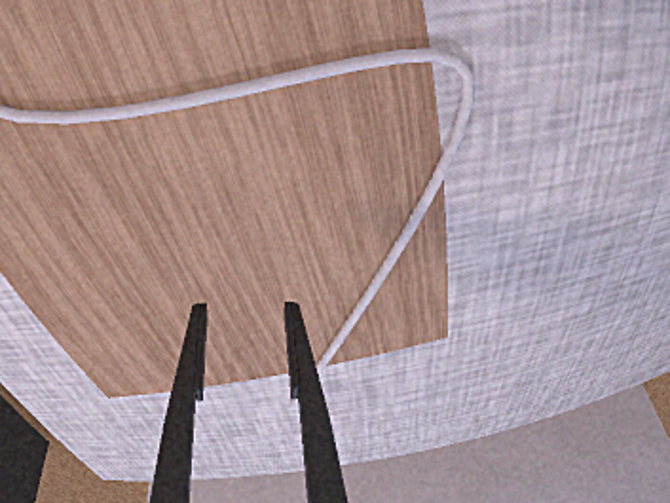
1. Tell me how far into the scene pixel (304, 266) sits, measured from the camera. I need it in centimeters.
27.2 cm
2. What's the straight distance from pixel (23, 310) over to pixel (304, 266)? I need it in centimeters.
18.4 cm
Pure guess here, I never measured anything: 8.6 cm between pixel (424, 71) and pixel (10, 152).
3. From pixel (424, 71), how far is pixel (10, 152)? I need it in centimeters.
19.9 cm
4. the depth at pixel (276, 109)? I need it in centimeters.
20.6 cm
